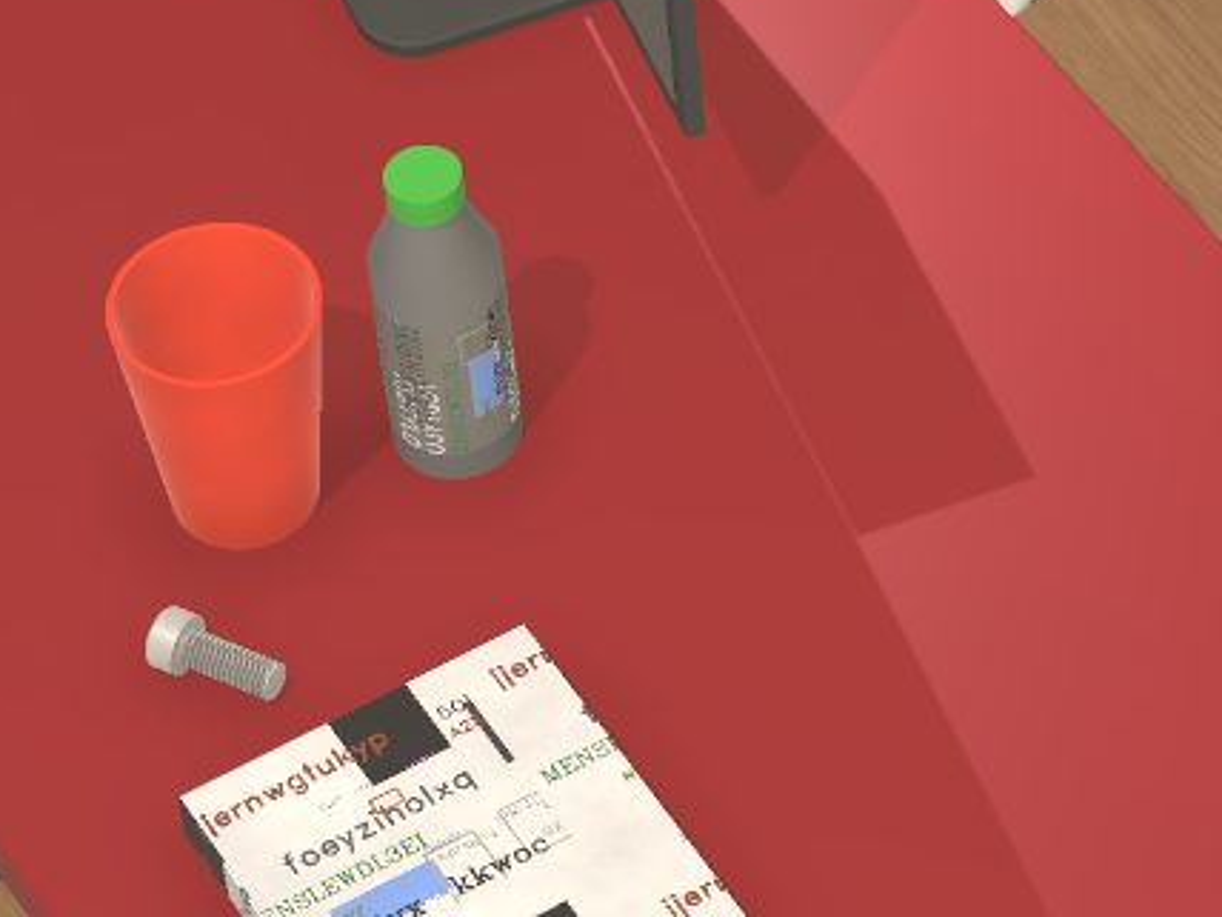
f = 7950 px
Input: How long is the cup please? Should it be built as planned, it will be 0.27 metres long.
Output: ~0.13 metres
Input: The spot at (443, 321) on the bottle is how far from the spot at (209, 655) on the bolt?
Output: ~0.16 metres
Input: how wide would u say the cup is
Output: ~0.07 metres
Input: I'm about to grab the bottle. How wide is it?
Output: ~0.05 metres
